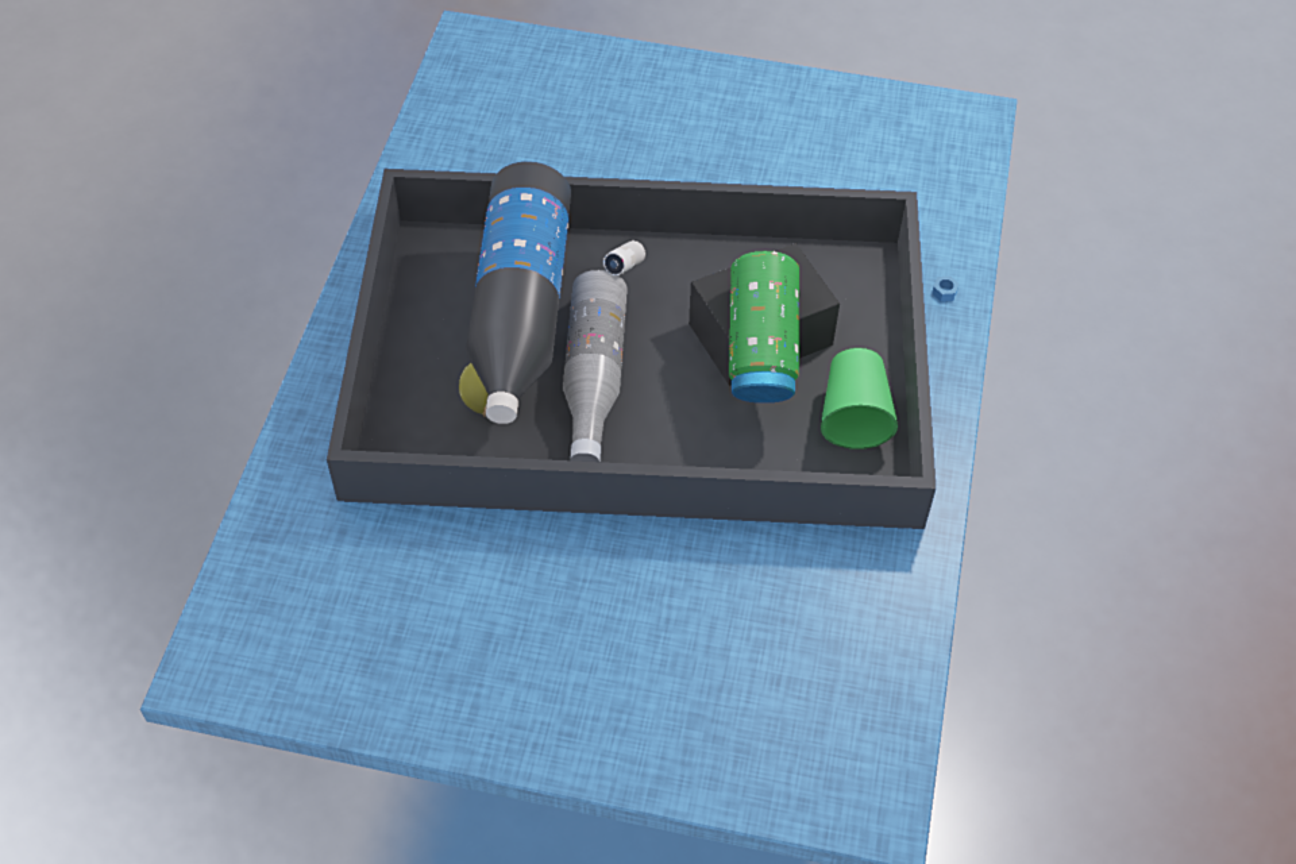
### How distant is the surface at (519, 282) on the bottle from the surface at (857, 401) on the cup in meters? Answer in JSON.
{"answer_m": 0.36}

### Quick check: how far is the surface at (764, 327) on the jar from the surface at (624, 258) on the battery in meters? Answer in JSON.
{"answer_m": 0.2}

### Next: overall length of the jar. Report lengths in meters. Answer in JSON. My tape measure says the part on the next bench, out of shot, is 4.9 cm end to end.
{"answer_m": 0.15}

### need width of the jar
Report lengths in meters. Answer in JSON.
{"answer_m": 0.07}

